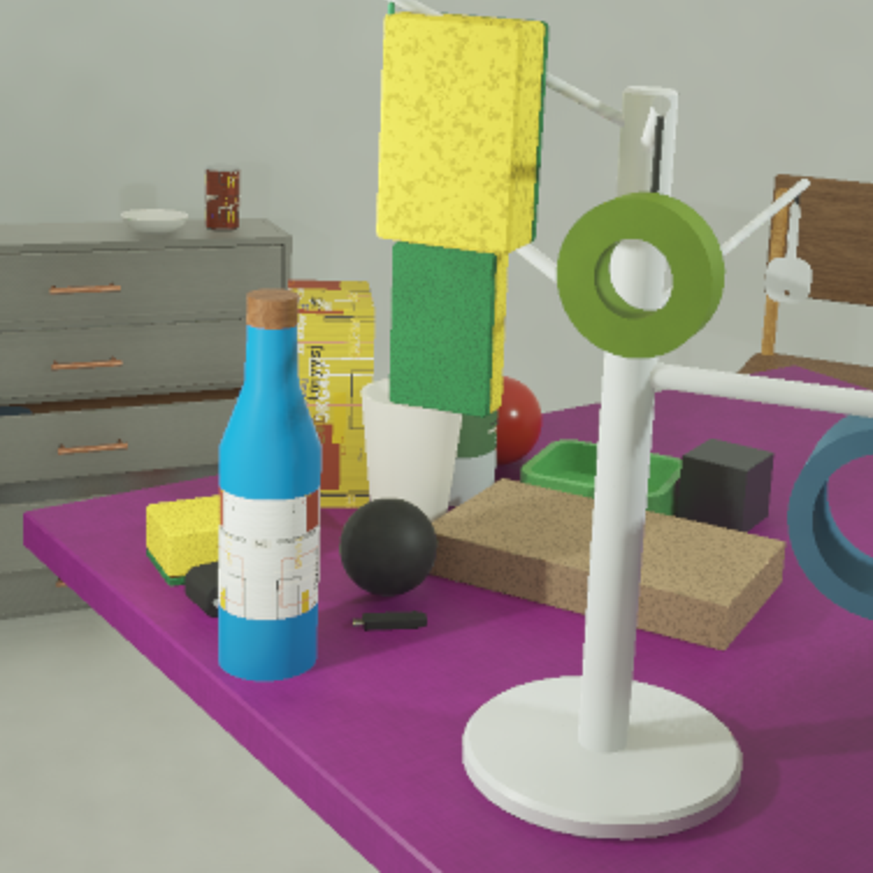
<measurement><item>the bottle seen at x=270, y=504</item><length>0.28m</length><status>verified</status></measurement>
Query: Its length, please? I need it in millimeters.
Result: 280
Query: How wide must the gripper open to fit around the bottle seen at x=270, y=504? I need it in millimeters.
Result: 69
